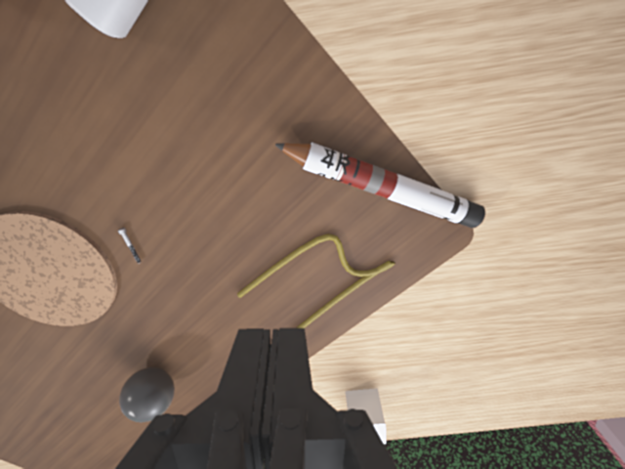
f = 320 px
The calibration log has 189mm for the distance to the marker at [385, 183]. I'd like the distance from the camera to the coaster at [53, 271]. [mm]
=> 228mm.
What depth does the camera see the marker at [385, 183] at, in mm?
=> 189mm.
